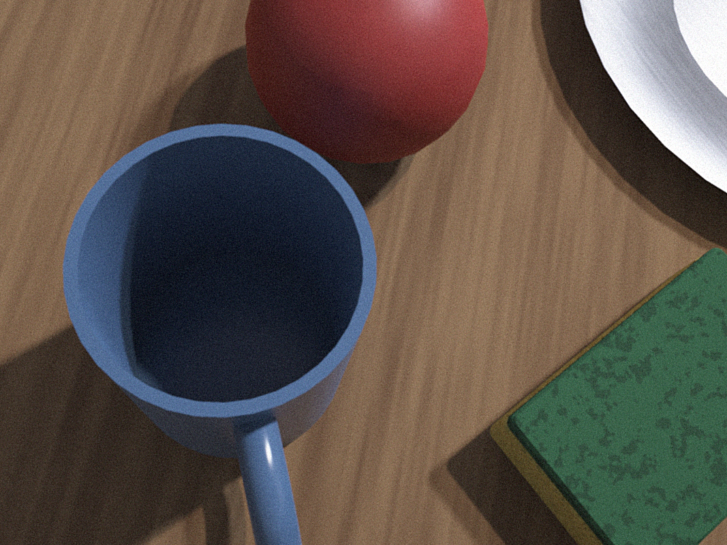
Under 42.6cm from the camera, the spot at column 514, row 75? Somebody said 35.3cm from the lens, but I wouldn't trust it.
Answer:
Yes
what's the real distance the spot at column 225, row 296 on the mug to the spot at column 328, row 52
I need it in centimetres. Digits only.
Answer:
8.3
